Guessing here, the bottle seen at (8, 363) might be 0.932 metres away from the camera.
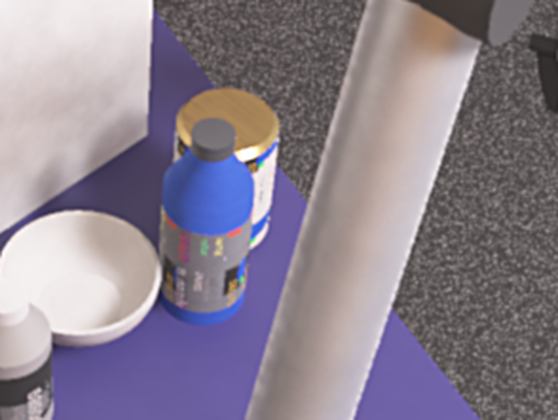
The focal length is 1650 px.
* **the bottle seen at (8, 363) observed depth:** 1.043 metres.
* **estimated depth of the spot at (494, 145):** 2.682 metres.
